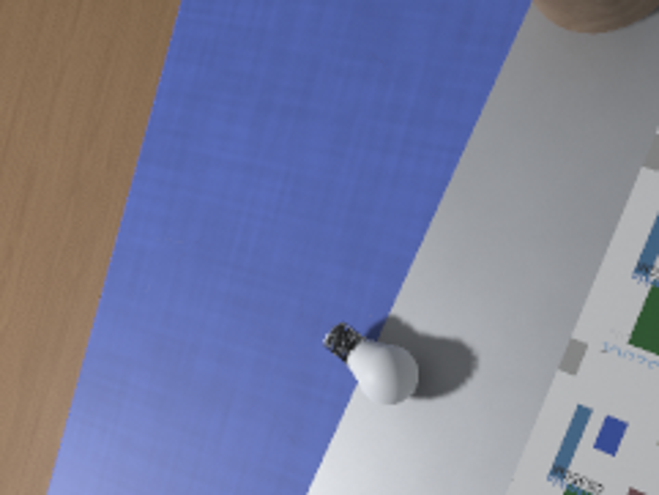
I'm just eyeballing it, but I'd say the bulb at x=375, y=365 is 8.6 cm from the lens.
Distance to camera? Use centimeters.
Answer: 40.7 cm
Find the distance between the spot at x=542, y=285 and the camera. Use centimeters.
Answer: 40.9 cm
